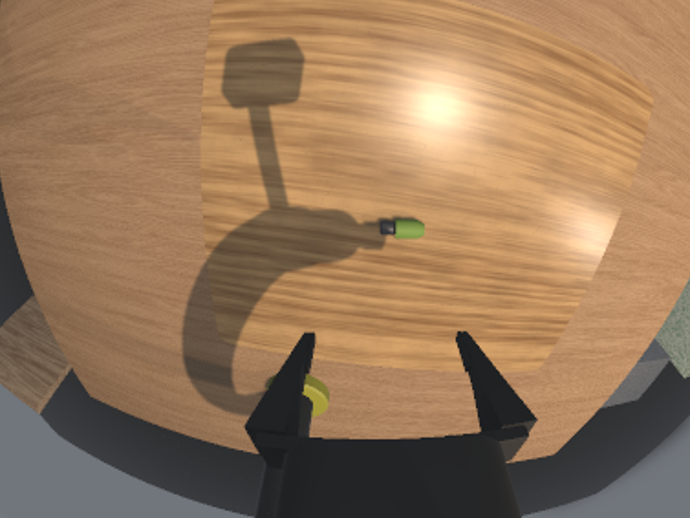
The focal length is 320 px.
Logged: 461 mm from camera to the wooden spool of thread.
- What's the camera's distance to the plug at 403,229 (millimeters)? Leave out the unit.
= 274
